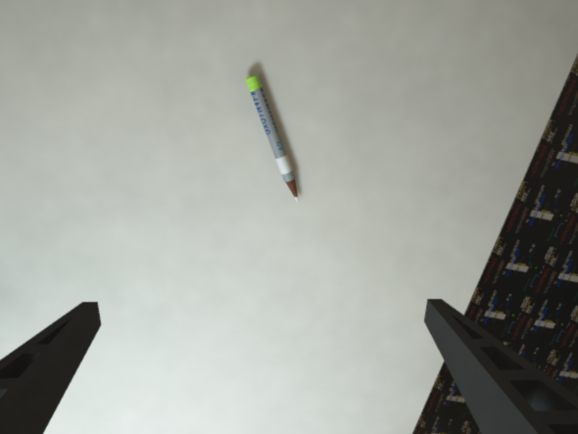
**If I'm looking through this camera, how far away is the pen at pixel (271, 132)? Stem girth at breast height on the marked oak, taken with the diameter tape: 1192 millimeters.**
Roughly 329 millimeters.

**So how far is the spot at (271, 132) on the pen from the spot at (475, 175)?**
Roughly 184 millimeters.

